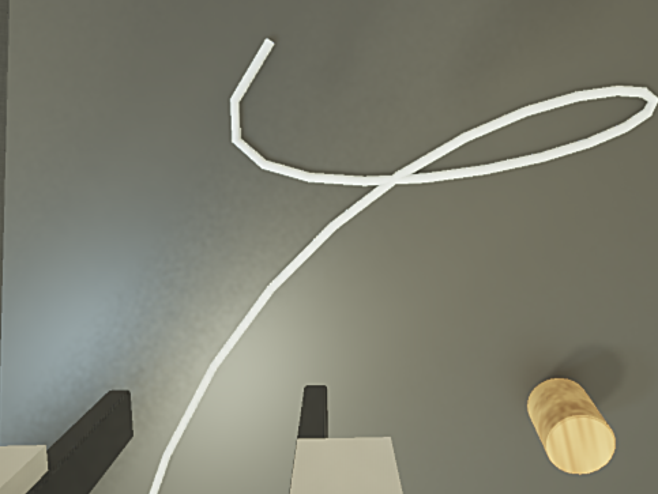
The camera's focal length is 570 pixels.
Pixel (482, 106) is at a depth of 22.5cm.
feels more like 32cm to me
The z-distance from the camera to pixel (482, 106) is 22.5cm.
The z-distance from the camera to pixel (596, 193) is 22.9cm.
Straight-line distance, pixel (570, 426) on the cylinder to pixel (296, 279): 12.4cm.
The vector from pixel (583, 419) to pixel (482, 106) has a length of 12.8cm.
